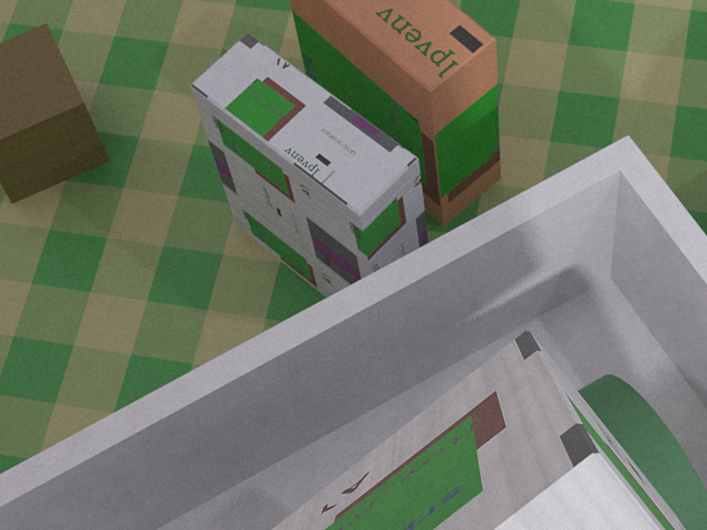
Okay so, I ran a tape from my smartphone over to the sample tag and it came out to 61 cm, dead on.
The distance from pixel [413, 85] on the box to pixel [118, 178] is 14 cm.
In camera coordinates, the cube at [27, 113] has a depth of 57 cm.
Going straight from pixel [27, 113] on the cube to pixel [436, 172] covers 15 cm.
